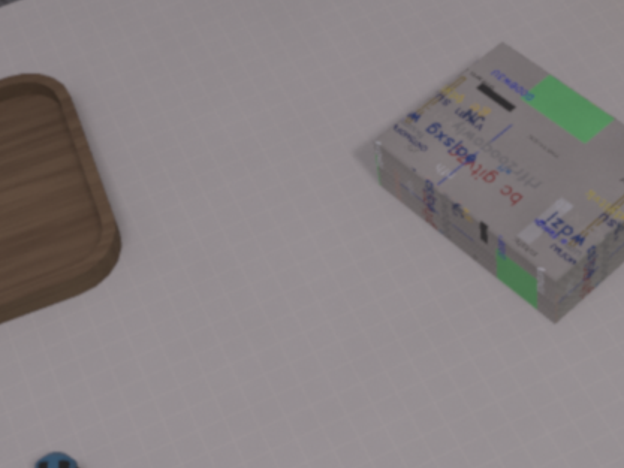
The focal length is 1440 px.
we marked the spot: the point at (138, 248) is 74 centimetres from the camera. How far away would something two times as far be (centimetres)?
148 centimetres
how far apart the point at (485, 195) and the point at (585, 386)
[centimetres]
10.2 centimetres
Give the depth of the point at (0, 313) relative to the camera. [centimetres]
71.7 centimetres
